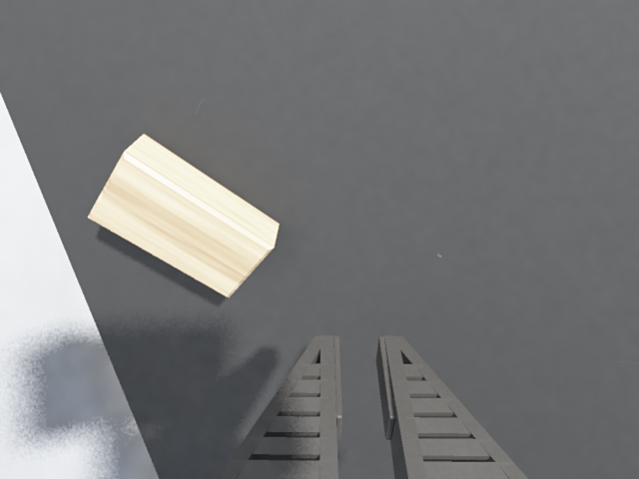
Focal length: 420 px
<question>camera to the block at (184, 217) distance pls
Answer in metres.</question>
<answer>0.119</answer>
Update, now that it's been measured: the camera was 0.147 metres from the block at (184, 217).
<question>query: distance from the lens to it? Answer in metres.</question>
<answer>0.147</answer>
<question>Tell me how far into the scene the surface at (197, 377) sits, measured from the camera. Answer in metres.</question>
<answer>0.224</answer>
